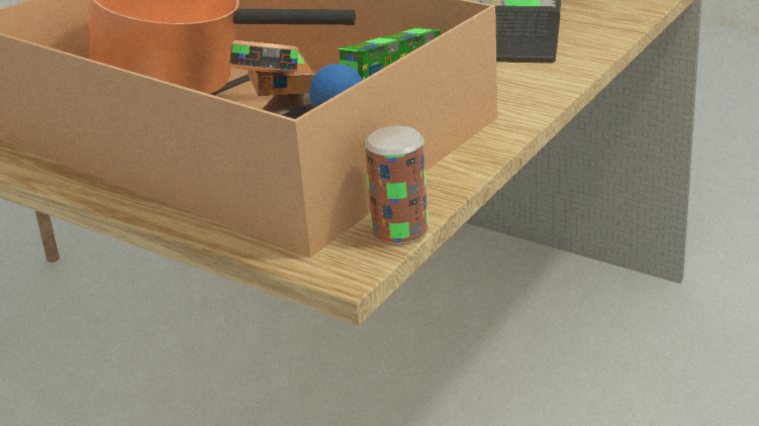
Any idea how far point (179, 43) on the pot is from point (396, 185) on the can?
425 mm

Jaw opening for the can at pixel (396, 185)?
64 mm

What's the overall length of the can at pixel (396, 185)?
132 mm

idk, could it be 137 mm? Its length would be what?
132 mm

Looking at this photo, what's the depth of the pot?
1348 mm

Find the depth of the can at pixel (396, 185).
1108 mm

